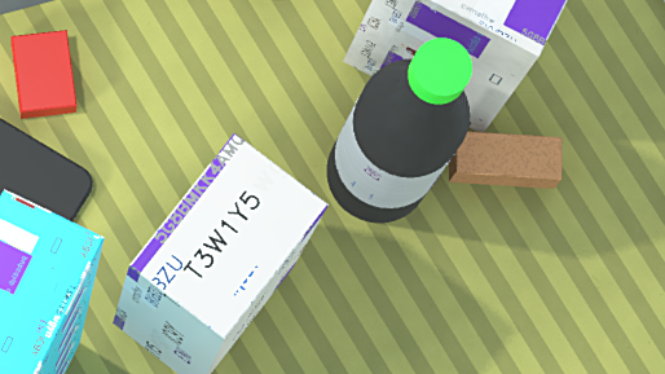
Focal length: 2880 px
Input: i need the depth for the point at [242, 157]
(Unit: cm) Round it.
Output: 149 centimetres, roughly.
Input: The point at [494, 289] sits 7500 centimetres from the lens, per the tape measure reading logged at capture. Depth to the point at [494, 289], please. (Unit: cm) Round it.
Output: I think there's been a mix-up: it looks like 166 centimetres, not 7500 centimetres.
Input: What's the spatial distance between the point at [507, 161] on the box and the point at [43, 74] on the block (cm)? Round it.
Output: The distance is about 27 centimetres.
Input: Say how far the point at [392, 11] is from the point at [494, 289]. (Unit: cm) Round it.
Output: Looks like 19 centimetres.
